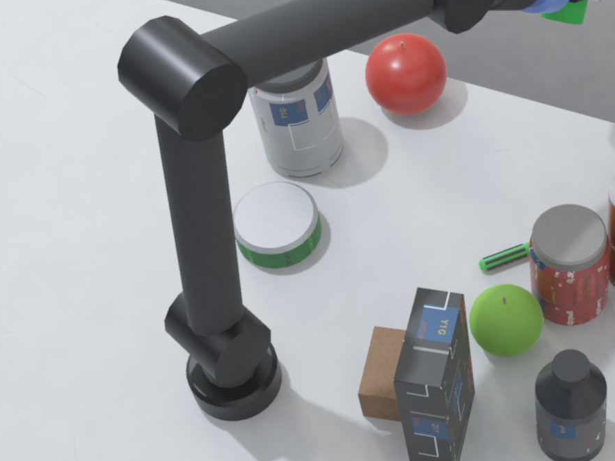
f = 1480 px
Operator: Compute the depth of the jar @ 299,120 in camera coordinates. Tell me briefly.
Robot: Maybe 1409 mm.
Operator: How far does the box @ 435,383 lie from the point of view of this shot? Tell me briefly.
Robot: It's roughly 1146 mm from the lens.
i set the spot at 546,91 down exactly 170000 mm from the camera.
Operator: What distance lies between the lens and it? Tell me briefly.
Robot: That 170000 mm doesn't fit this picture. I'd estimate 2065 mm.
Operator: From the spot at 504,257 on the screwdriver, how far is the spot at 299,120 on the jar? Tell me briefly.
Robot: 233 mm or so.
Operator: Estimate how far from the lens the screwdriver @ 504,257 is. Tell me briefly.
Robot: 1387 mm, roughly.
